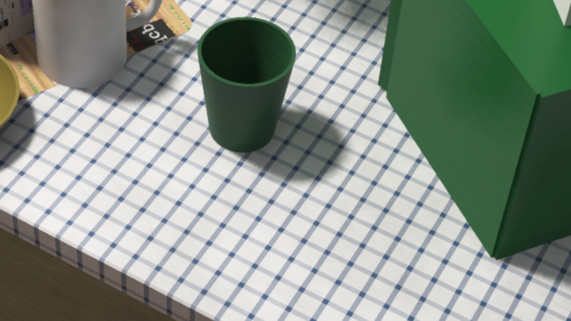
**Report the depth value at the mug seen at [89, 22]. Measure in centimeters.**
113.9 centimetres

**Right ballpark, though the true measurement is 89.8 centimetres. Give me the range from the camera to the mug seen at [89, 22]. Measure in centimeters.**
89.8 centimetres

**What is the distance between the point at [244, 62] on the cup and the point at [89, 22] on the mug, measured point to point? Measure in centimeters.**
10.5 centimetres

